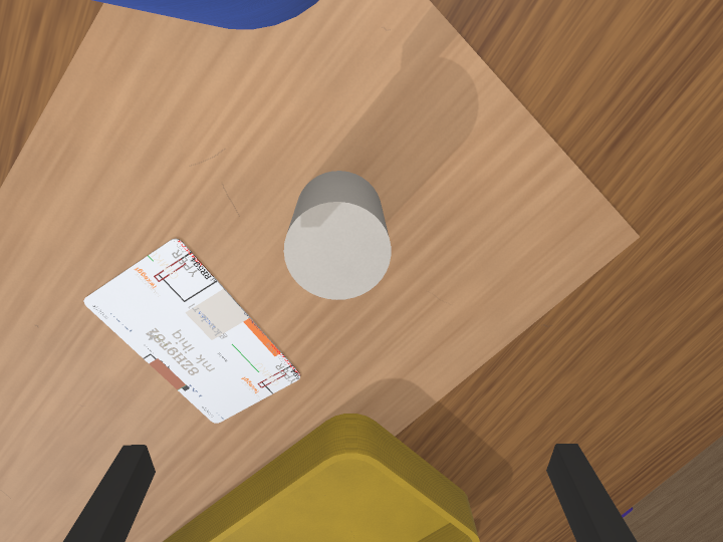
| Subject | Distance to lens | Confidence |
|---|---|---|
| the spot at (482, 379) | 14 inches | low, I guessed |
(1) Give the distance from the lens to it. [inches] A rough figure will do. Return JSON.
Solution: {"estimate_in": 8}
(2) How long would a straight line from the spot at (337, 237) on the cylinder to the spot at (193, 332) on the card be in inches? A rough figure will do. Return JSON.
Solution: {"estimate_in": 4}
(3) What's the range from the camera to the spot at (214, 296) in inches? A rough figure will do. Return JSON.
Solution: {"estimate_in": 7}
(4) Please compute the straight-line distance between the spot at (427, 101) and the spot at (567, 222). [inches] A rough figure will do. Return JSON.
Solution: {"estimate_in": 3}
